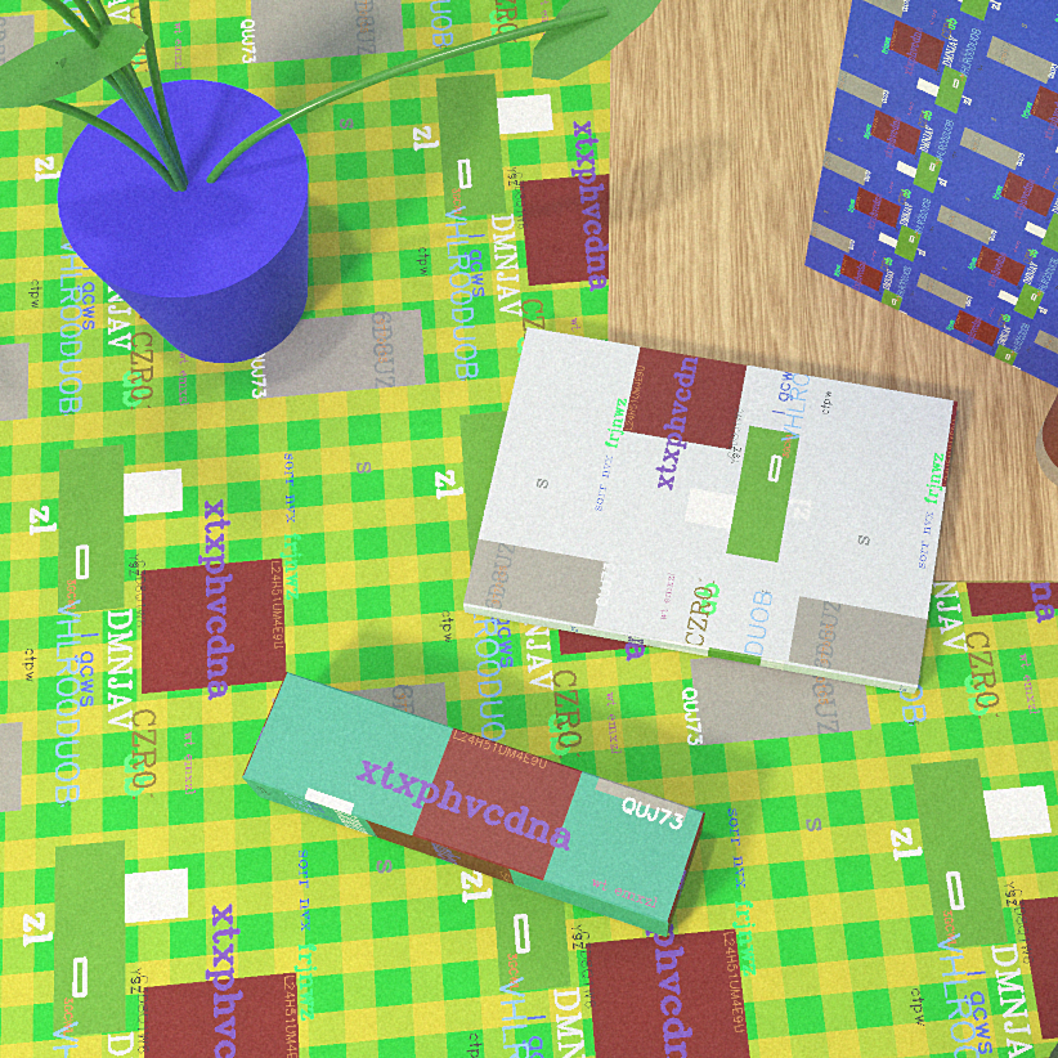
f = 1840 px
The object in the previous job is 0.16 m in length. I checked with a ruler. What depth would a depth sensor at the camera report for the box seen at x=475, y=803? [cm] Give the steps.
Real size ≈ 18.2 cm
Edge pixels: (262, 729), (686, 874)
Apparent size = √((686 - 262)² + (874 - 729)²) = 448 px
Depth = focal length · real size / apparent size = 1840 · 18.2 / 448 = 74.8 cm
